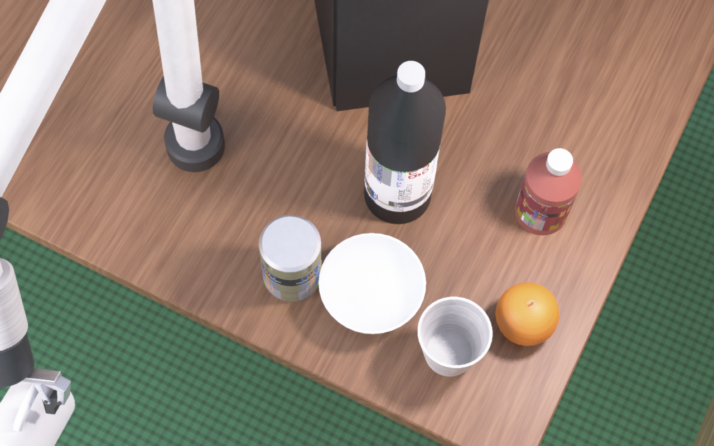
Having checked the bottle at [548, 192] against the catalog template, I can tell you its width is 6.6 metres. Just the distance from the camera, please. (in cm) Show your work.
6.6 metres can't be right, so I'll go by the picture.
True size ≈ 6.6 cm
Endpoints: (523, 181), (573, 201)
Apparent size = √((573 - 523)² + (201 - 181)²) = 54 px
Focal length ≈ 1270 px
Depth = focal length · true size / apparent size = 1270 · 6.6 / 54 = 155.2 cm
